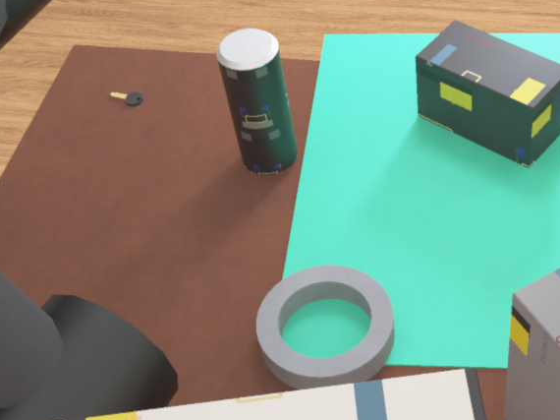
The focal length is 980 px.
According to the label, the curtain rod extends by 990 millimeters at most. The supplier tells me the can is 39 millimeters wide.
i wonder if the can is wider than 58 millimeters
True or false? false
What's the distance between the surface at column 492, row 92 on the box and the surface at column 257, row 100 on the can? 153 millimeters
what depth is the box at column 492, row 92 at 644 millimeters
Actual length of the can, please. 102 millimeters
